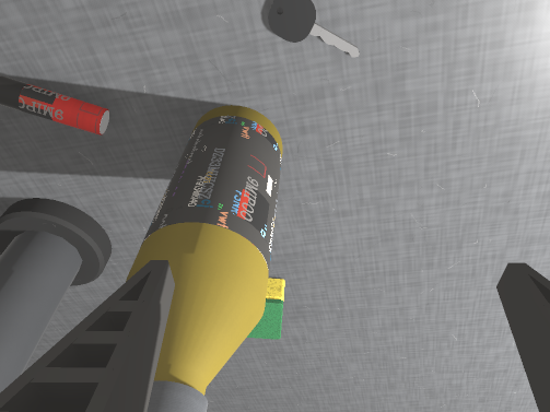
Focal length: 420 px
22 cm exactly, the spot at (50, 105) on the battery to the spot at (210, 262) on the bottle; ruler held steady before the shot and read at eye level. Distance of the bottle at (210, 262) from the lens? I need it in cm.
22.2 cm
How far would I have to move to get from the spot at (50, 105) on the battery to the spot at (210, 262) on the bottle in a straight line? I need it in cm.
22 cm
